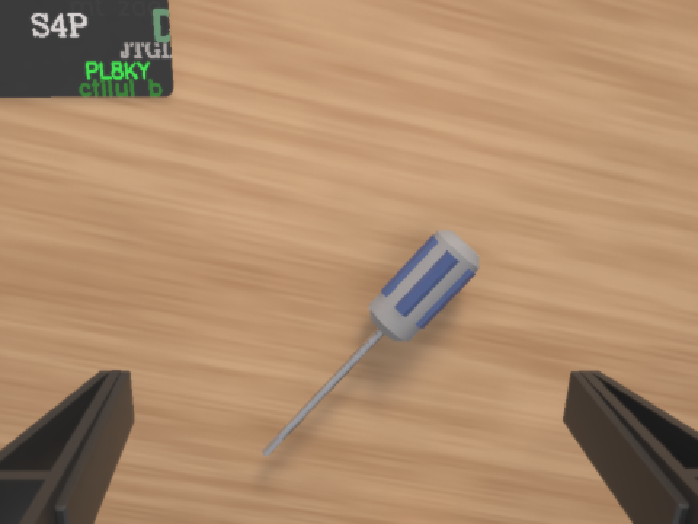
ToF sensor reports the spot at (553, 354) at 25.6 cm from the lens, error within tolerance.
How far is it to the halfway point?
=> 12.8 cm
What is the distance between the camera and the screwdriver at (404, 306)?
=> 22.1 cm
